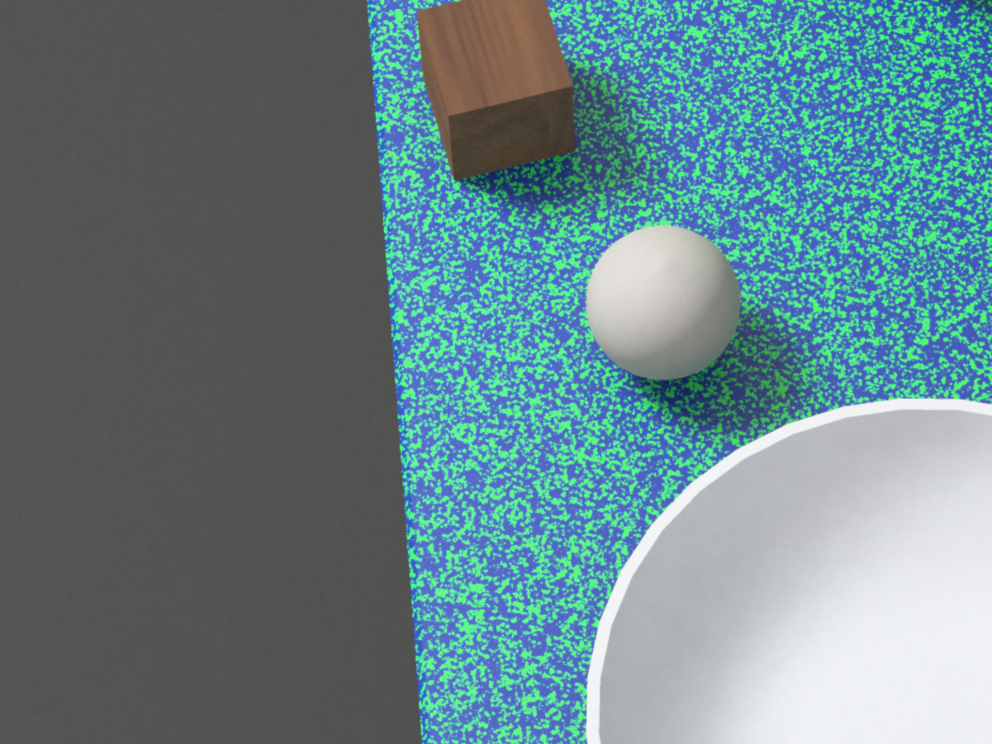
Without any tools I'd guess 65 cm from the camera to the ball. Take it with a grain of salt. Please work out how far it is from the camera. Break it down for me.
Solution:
Physical span: about 3.9 cm
Edges: (586, 302), (740, 302)
Span in pixels = 740 - 586 = 154 px
Focal length: about 3920 px
Depth = focal length * physical span / span in pixels = 3920 * 3.9 / 154 = 99.3 cm
